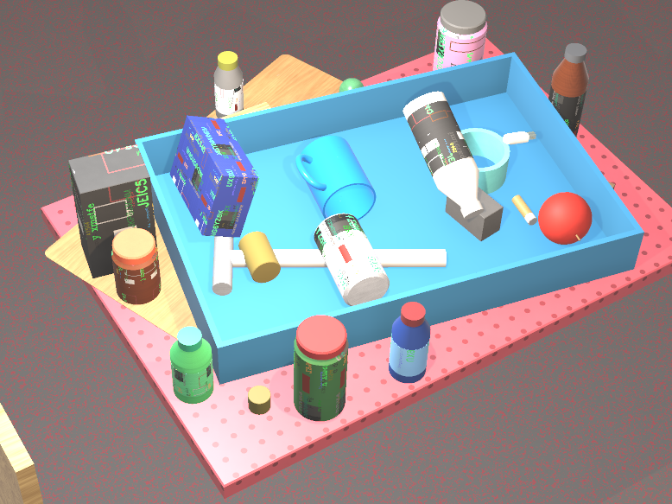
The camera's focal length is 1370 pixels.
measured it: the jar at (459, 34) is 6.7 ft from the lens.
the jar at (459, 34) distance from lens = 6.7 ft
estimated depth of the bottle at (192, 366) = 5.5 ft
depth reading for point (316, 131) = 6.7 ft
